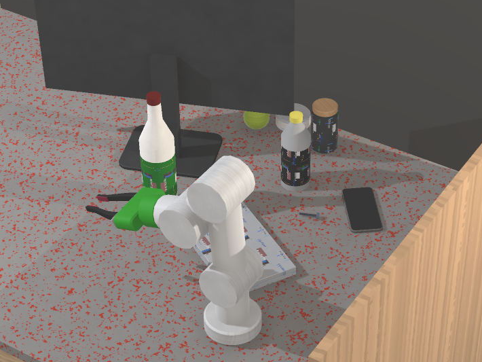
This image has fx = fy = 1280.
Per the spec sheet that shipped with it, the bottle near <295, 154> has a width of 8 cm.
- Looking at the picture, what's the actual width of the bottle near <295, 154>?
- 8 cm
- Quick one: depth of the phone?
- 348 cm
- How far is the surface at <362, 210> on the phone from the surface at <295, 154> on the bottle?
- 24 cm
